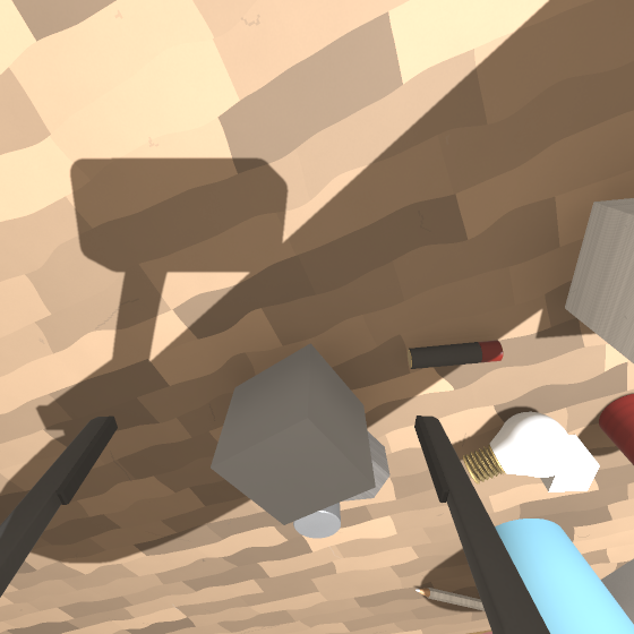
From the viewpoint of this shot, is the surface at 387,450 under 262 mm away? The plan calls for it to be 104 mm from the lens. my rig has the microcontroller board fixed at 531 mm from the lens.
yes

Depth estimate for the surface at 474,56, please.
125 mm

